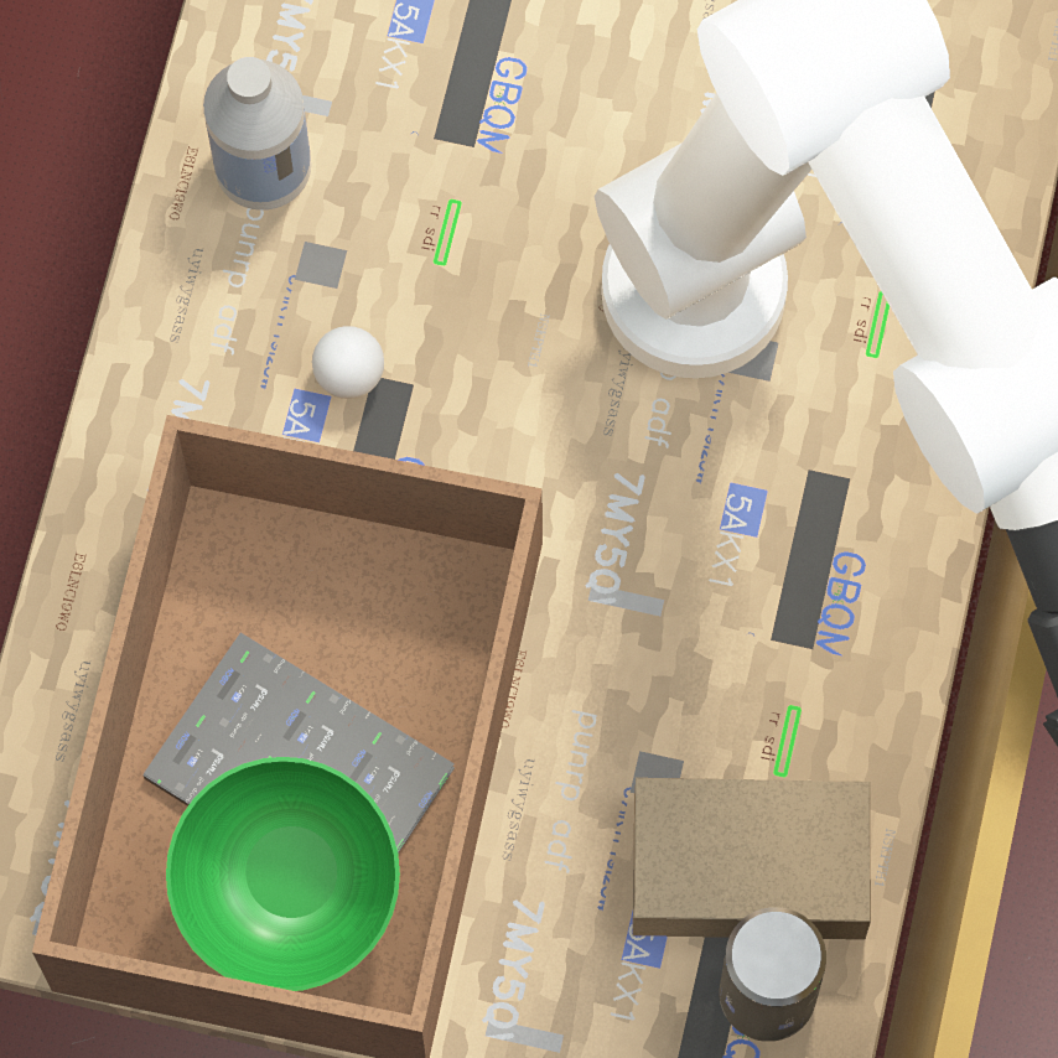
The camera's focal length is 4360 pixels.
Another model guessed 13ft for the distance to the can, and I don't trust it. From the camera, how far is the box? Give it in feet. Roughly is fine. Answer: around 10ft
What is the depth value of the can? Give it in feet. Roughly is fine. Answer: around 9ft
